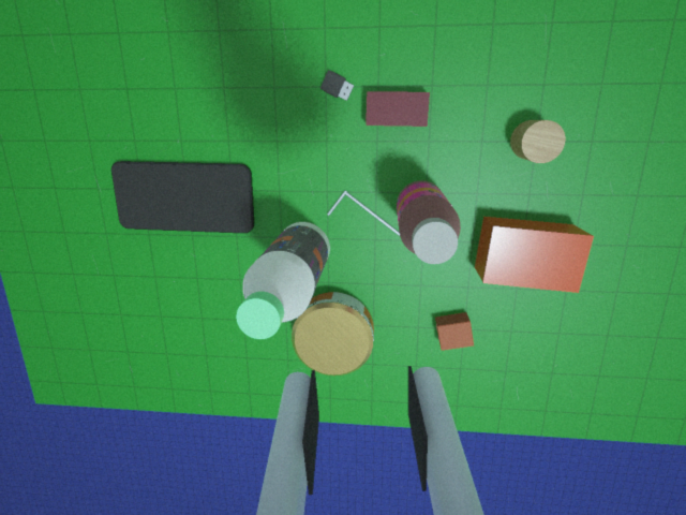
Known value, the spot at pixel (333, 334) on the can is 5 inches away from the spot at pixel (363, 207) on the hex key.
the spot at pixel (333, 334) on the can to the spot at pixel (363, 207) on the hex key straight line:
5 inches
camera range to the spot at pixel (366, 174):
16 inches
